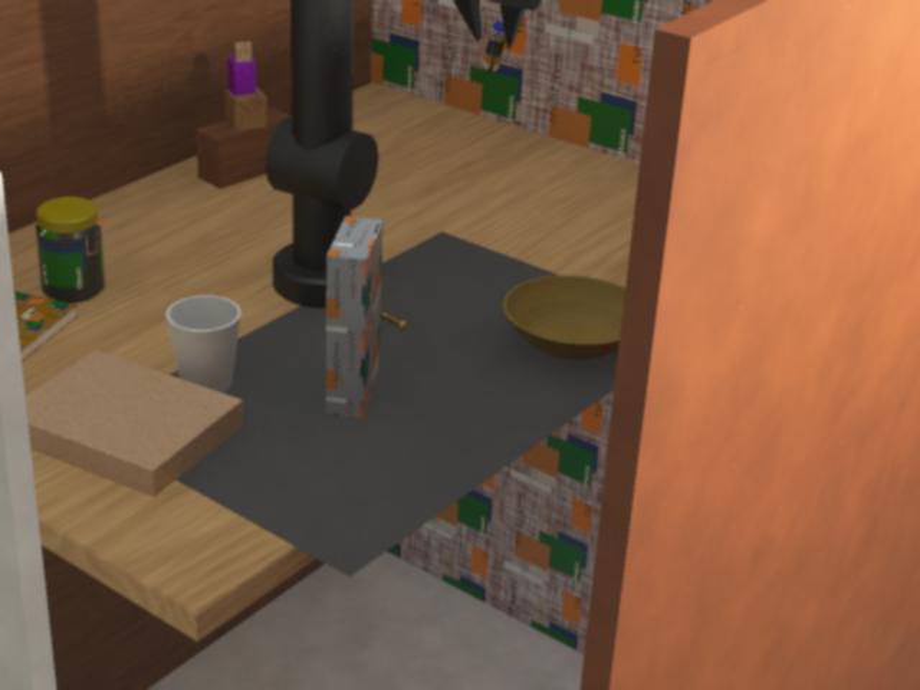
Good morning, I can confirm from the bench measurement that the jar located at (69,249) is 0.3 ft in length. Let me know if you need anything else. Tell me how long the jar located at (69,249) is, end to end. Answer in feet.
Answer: The span of the jar located at (69,249) along its longest direction is 0.3 ft.
